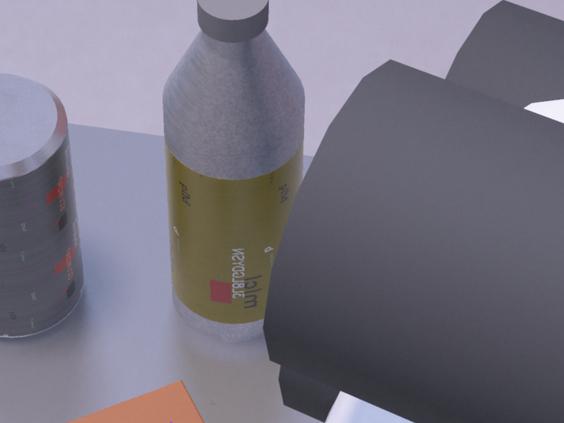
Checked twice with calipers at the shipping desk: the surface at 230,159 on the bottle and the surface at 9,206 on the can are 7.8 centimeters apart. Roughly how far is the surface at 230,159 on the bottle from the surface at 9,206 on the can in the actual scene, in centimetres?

7.8 centimeters

